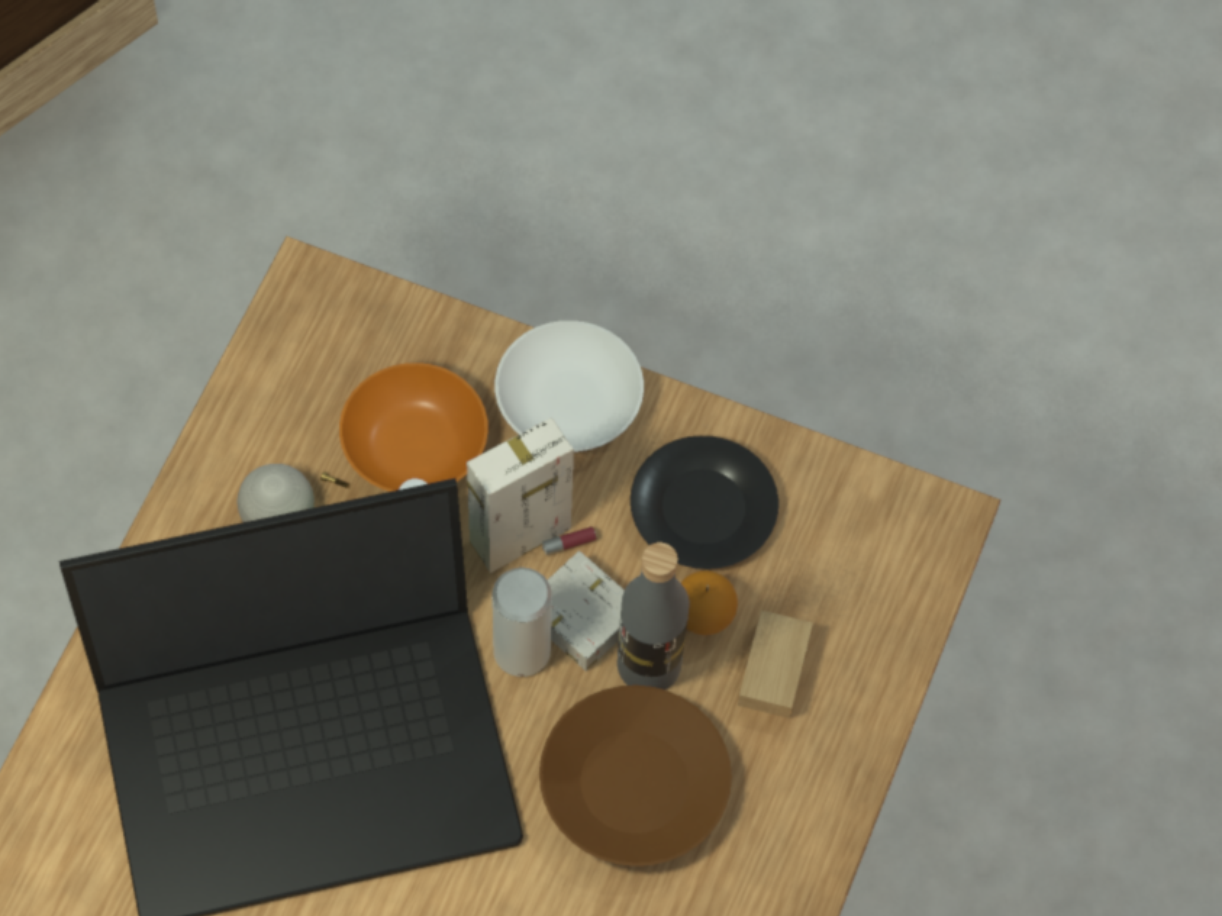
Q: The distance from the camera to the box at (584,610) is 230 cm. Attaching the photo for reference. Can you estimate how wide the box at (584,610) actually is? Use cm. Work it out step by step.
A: Depth ≈ 230.0 cm (from the question)
Opposite edges: (548, 579), (617, 641)
Apparent span = √((617 - 548)² + (641 - 579)²) = 93 px
Focal length ≈ 2950 px
True span = depth · apparent span / focal length = 230.0 · 93 / 2950 = 7.3 cm
